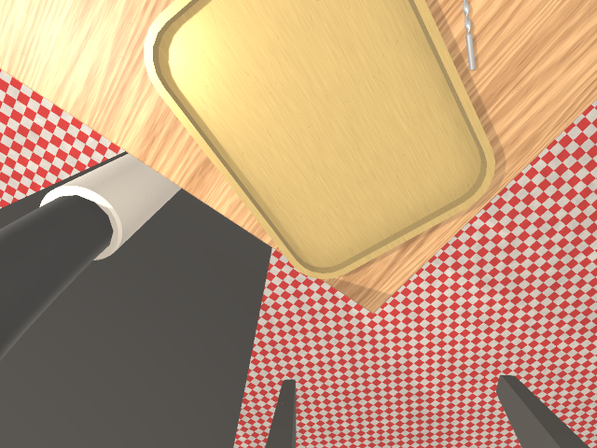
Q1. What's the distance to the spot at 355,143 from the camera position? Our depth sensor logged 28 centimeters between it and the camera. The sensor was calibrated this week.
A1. 28 centimeters

